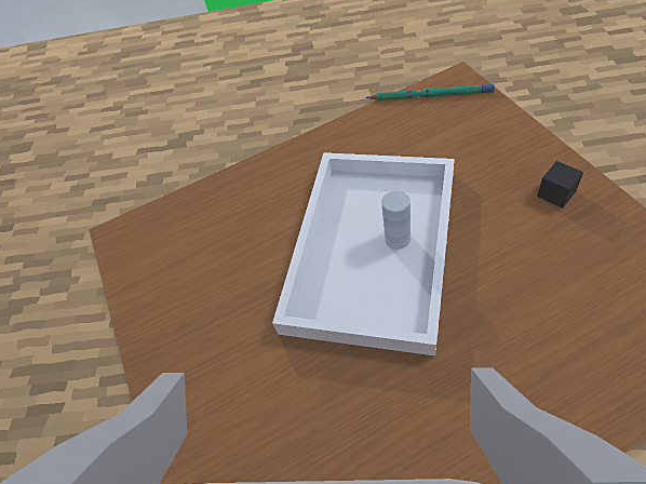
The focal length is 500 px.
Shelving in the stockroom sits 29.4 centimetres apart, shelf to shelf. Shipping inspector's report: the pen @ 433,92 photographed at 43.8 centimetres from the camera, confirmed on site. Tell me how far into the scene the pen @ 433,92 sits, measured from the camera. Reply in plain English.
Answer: From what you told me, 43.8 centimetres.
